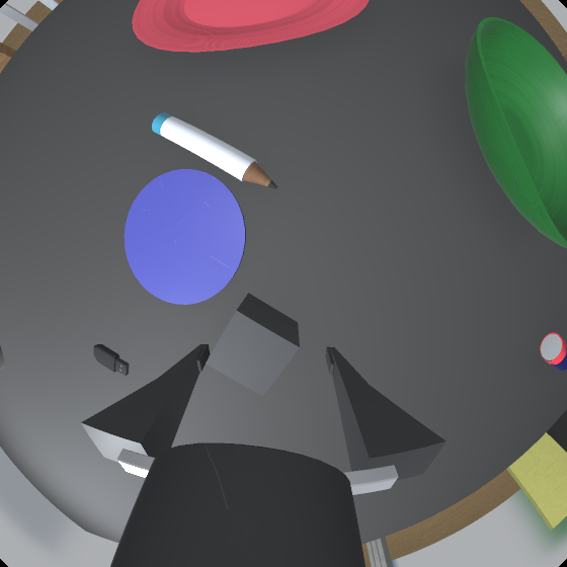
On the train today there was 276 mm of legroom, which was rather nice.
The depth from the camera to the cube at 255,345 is 124 mm.
